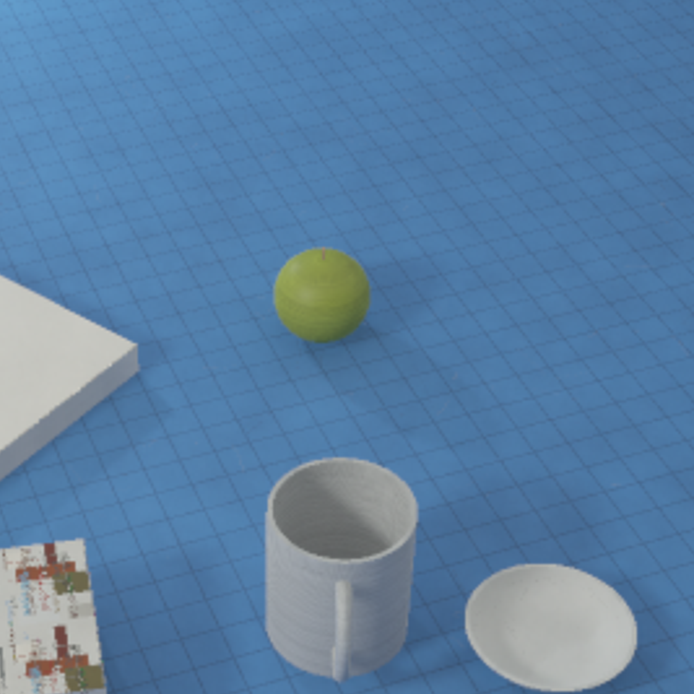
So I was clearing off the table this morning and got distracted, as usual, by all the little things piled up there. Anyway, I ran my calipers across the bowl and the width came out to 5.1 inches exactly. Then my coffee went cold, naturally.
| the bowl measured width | 5.1 inches |
